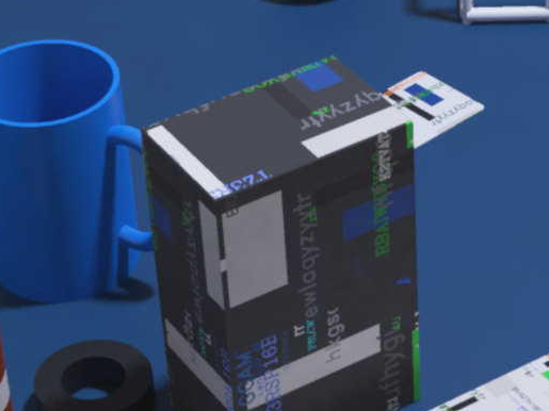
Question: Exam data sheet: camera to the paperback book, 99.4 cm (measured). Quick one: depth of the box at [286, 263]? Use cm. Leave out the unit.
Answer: 104.8

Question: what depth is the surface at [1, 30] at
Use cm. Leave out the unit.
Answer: 143.9

